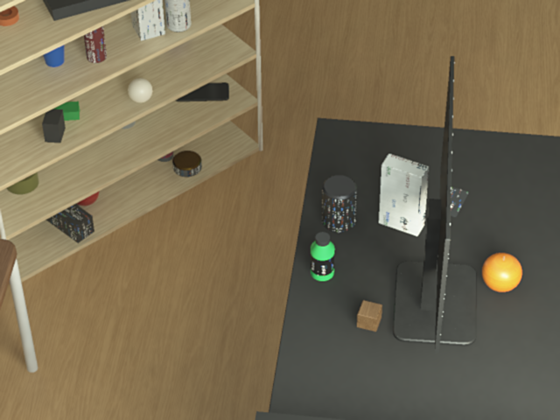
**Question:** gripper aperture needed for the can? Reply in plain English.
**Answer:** For the can, the width is 0.07 m.

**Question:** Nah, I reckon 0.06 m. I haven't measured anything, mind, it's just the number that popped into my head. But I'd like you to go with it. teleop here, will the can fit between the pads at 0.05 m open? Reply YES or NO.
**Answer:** NO

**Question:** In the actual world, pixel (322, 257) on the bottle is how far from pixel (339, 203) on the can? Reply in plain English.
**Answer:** The direct distance between pixel (322, 257) on the bottle and pixel (339, 203) on the can works out to 0.14 m.

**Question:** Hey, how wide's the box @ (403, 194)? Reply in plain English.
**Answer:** The true width of the box @ (403, 194) is 0.1 m.

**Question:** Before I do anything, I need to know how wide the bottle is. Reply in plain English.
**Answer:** Width-wise, the bottle comes in at 0.05 m.

